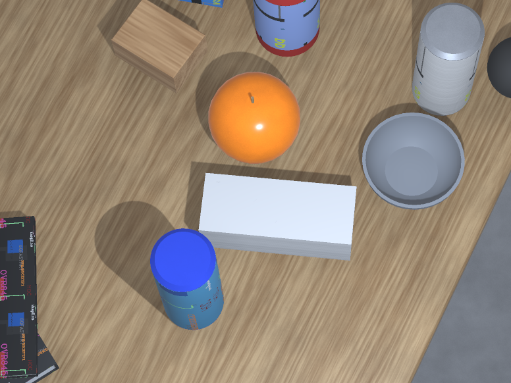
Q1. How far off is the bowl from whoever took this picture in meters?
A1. 1.45 m

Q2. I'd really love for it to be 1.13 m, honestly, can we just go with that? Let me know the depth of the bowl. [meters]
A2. 1.45 m

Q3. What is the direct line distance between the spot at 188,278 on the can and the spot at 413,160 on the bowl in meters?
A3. 0.27 m

